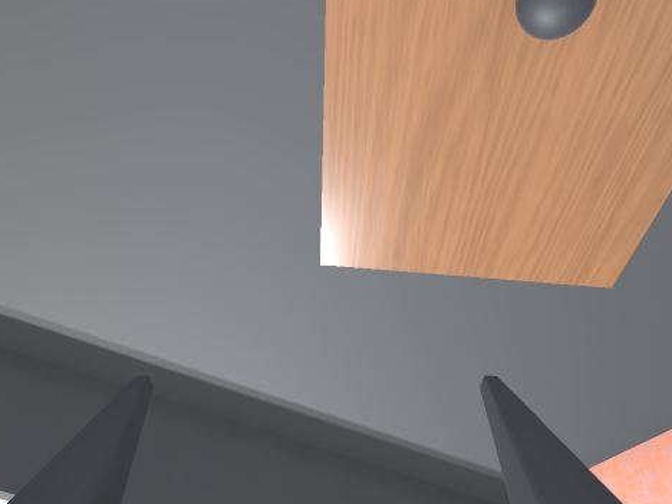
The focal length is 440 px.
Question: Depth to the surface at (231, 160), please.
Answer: I'd estimate 338 millimeters.

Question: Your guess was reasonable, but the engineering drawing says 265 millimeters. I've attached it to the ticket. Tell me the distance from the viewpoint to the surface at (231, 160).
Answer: It's 265 millimeters, as stated.

